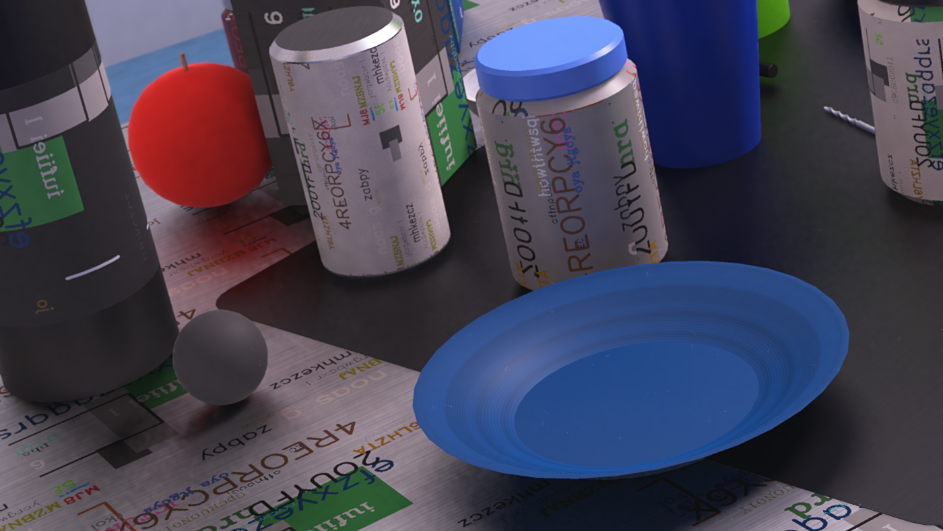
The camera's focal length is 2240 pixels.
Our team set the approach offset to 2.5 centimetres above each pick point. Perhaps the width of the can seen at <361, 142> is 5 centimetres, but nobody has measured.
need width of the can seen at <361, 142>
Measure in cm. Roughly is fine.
7
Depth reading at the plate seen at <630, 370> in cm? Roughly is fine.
96
